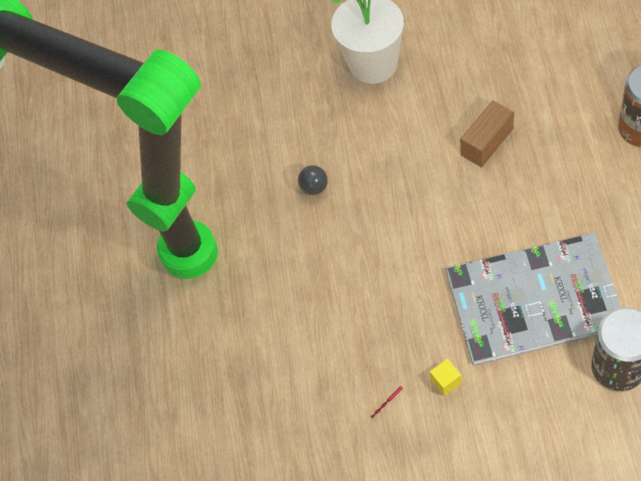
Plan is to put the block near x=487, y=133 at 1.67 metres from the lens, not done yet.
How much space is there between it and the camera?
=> 1.63 metres.
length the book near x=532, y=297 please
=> 0.21 metres.
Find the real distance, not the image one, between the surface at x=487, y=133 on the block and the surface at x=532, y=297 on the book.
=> 0.26 metres.
